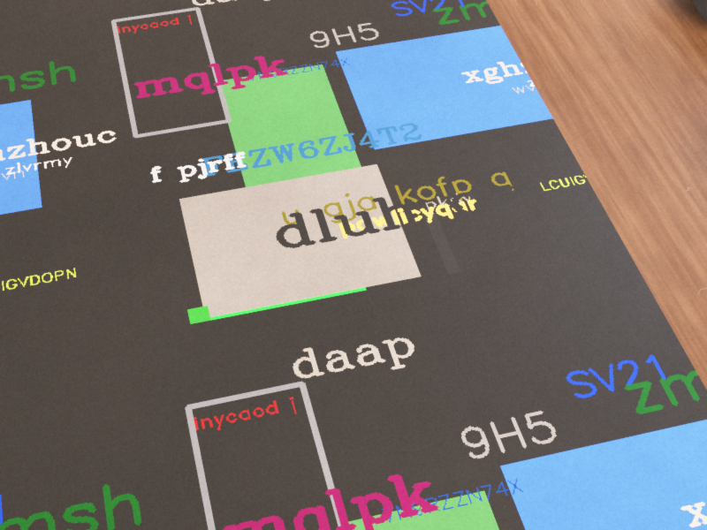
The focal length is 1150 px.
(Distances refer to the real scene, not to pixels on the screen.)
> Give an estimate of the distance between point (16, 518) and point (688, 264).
0.19 m.
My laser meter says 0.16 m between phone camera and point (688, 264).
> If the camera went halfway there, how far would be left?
0.08 m.
